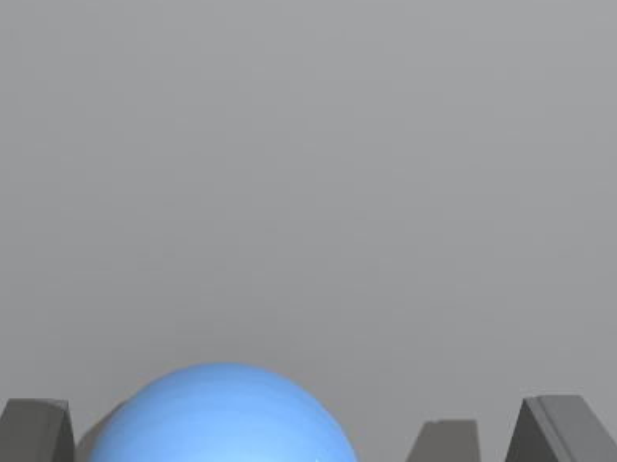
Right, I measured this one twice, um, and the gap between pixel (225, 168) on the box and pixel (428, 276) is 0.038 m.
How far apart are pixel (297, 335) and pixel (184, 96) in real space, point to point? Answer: 0.044 m
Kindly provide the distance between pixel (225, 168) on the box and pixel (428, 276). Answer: 0.038 m
